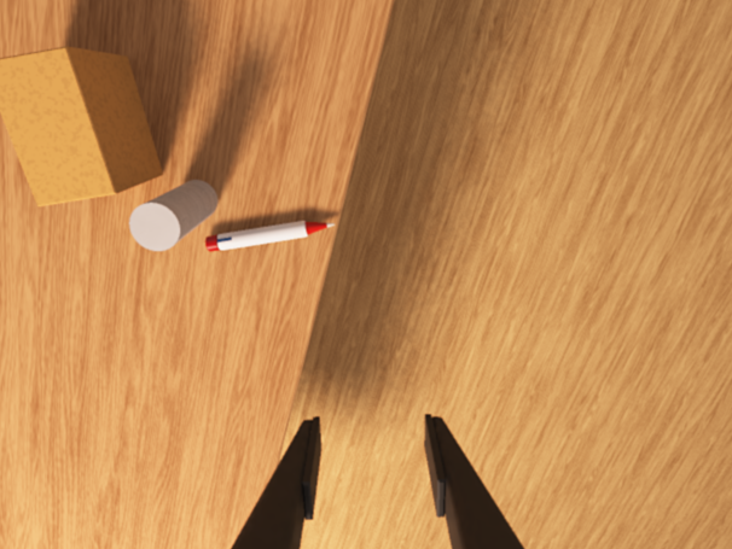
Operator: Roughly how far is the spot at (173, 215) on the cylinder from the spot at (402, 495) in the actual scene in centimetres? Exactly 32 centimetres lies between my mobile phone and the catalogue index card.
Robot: About 144.8 centimetres.
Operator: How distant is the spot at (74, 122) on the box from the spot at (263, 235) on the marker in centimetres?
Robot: About 14.3 centimetres.
